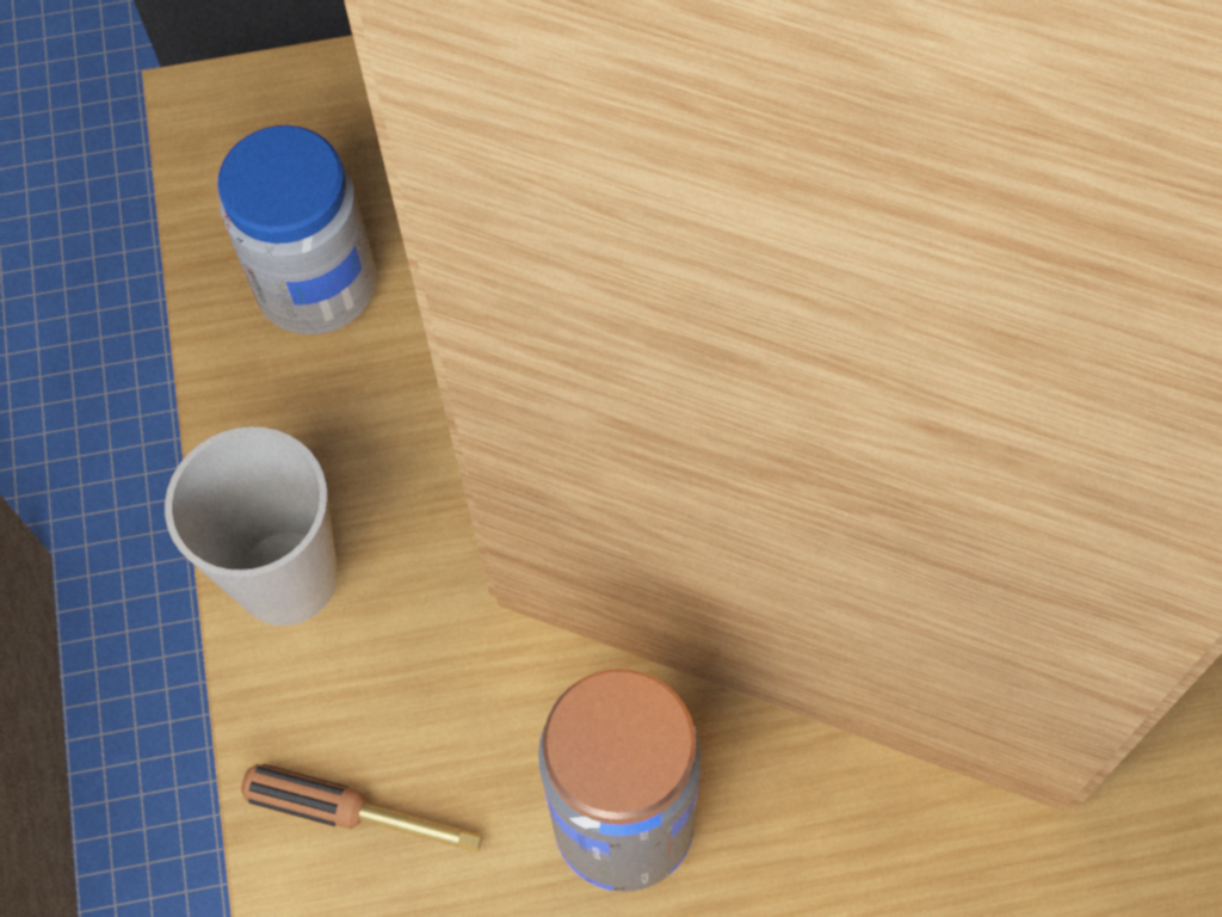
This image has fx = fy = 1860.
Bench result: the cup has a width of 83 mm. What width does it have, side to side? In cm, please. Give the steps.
Actual span = 8.3 cm (as stated)
Answer: 8.3 cm
